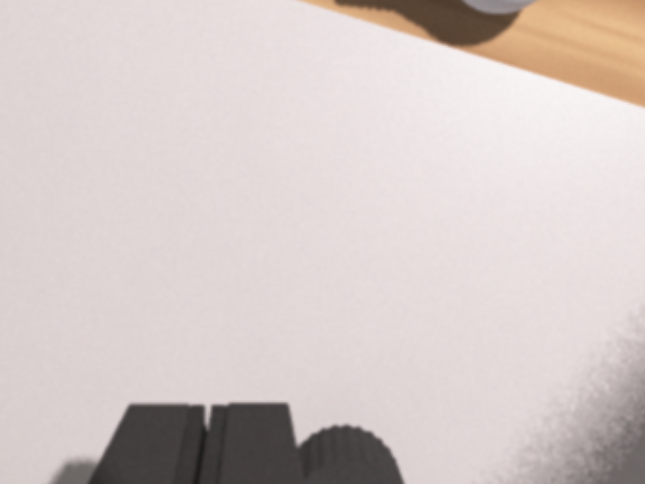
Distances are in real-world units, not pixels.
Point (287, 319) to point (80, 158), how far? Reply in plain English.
Between point (287, 319) and point (80, 158), the distance is 55 mm.
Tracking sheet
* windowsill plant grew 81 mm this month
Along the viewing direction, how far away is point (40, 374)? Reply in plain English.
The depth of point (40, 374) is 163 mm.
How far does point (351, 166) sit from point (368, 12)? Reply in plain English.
The Euclidean distance from point (368, 12) to point (351, 166) measures 32 mm.
